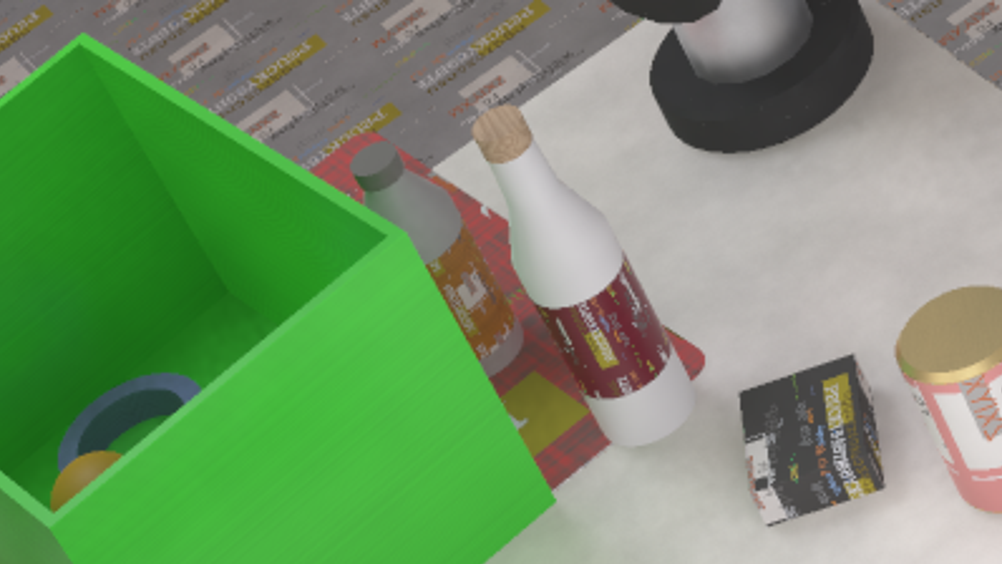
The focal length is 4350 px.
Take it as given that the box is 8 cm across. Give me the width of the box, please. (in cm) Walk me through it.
Real span ≈ 8.0 cm (from the question)
There's nothing to calculate: the width is 8.0 cm.
